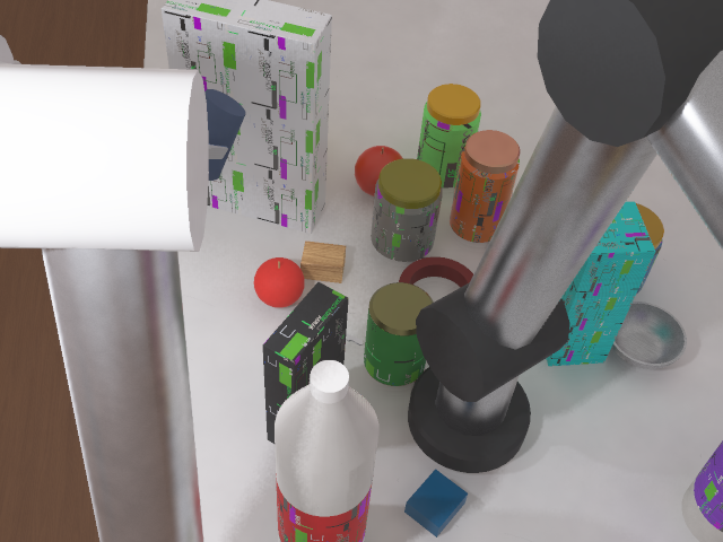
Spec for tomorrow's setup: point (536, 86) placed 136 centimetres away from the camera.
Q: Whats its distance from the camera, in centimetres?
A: 144.2 cm.
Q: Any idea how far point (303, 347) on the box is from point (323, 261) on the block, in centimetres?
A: 28.4 cm.
